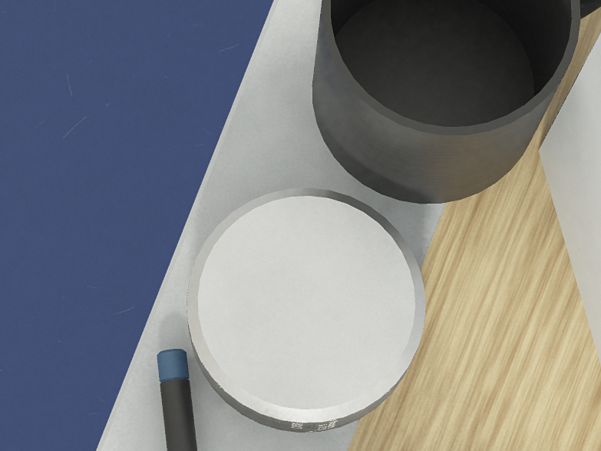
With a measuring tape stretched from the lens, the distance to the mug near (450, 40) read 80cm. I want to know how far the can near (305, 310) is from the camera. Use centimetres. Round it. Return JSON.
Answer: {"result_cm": 74}
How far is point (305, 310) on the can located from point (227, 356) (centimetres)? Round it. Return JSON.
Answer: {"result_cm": 3}
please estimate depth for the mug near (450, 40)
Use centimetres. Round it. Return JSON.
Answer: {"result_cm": 80}
